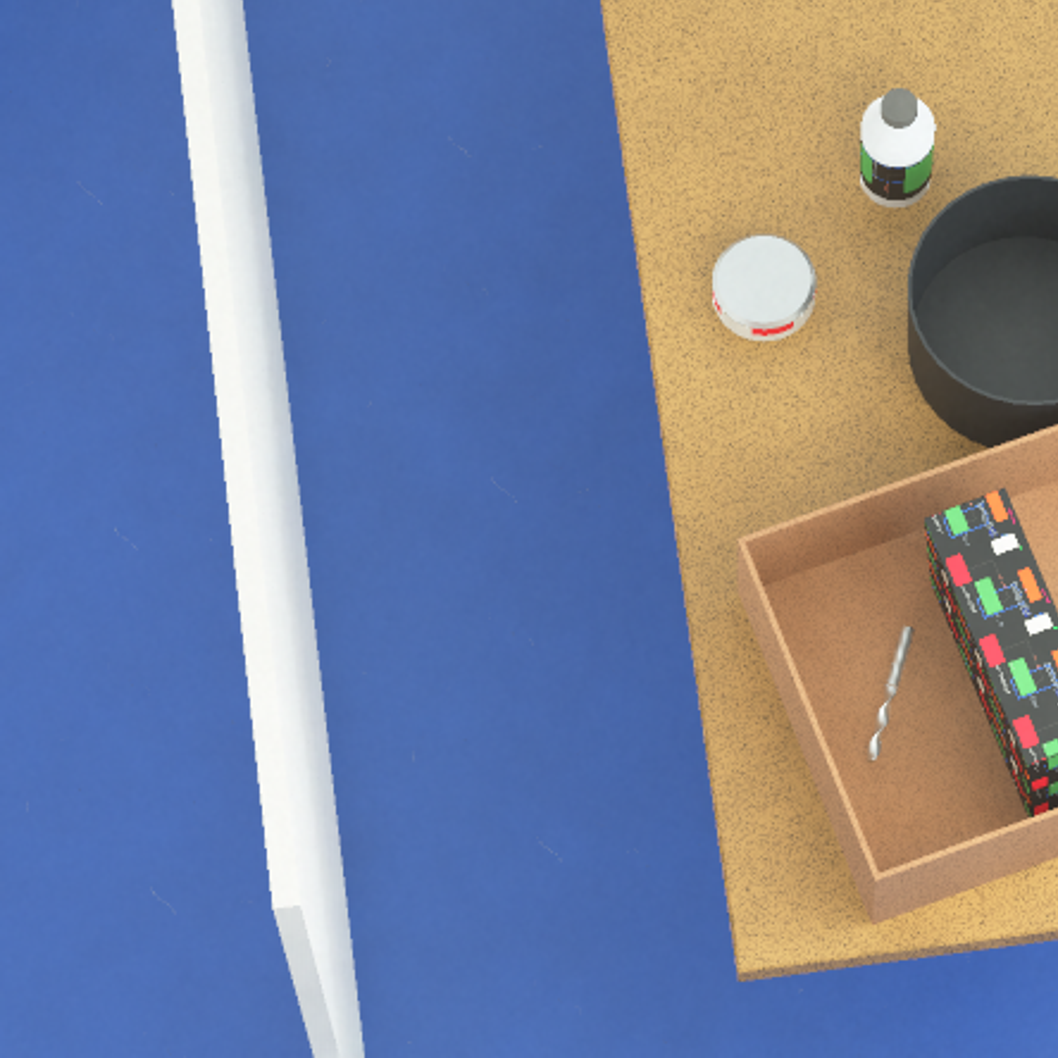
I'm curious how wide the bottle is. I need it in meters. 0.06 metres
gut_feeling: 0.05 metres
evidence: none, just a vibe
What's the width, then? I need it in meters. 0.06 metres
